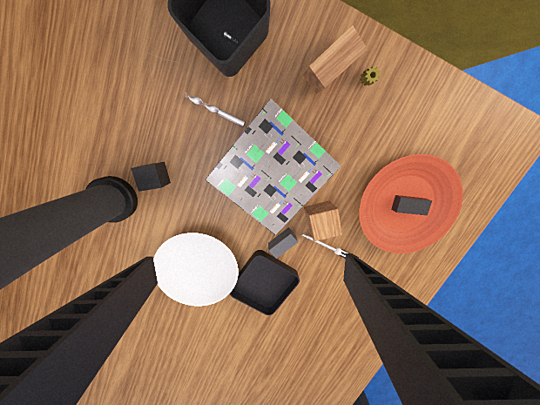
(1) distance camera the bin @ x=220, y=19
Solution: roughly 36.2 cm
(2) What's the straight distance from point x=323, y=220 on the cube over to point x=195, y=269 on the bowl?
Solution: roughly 29.8 cm
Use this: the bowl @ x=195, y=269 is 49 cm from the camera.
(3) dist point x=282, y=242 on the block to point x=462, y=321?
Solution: roughly 192 cm
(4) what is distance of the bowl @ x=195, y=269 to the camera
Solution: 49 cm
